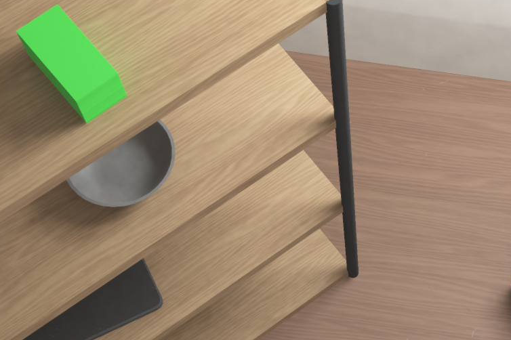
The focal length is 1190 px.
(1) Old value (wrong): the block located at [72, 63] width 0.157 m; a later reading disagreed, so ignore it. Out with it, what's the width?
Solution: Looks like 0.041 m.
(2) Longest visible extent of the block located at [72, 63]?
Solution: Somewhere around 0.088 m.
